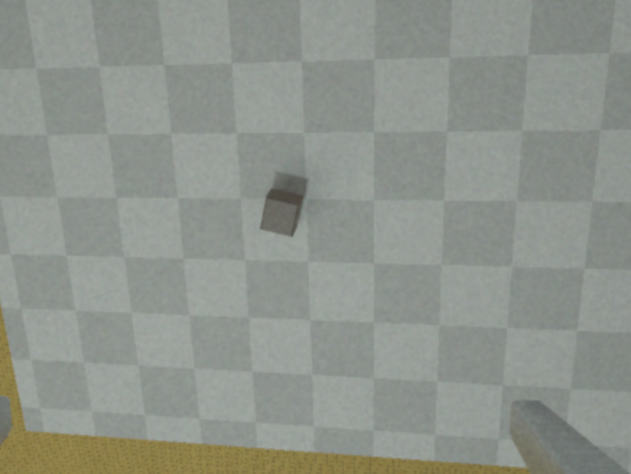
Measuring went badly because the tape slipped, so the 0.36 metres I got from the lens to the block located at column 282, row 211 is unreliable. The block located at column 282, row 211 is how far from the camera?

0.322 metres.

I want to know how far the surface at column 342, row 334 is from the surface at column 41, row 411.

0.233 metres.

